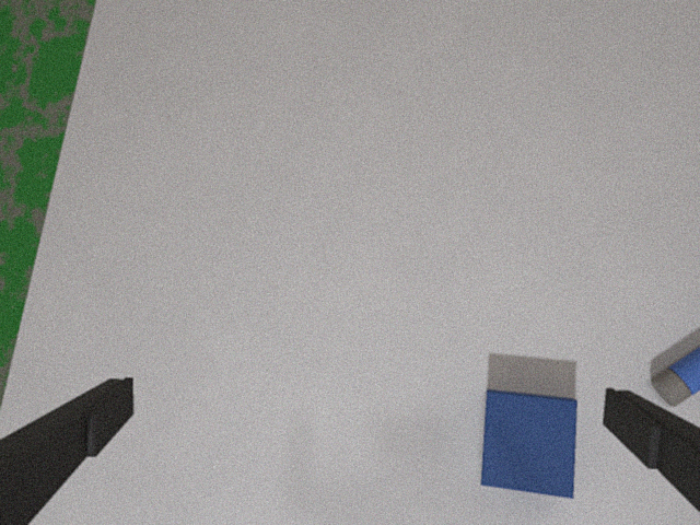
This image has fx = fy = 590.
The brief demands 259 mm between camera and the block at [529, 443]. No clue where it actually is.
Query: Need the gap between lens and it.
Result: 331 mm
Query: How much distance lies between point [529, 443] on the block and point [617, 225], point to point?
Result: 143 mm
